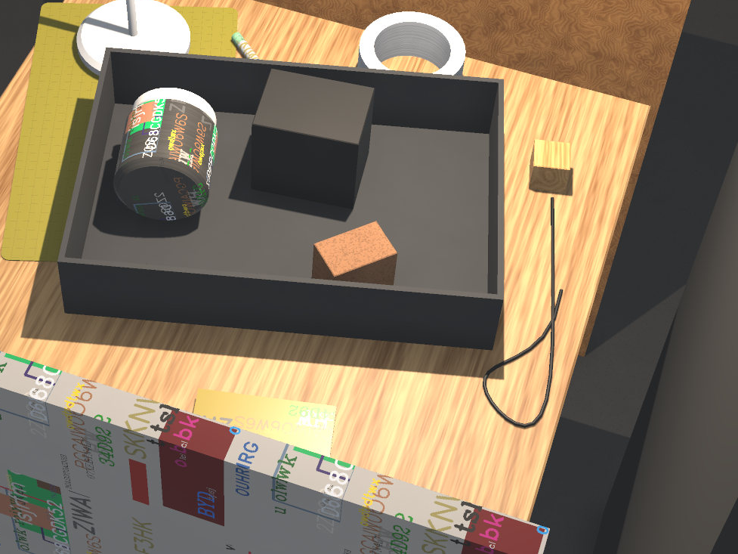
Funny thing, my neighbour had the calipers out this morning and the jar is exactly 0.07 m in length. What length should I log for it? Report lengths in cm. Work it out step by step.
Physical span = 7.0 cm (from the question)
There's nothing to calculate: the length is 7.0 cm.
